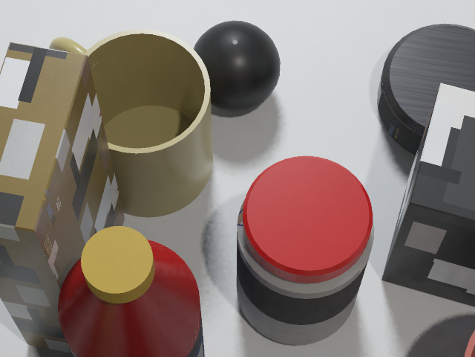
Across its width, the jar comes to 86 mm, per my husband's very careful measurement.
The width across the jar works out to 86 mm.
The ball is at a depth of 829 mm.
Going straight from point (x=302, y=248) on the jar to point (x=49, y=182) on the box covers 170 mm.
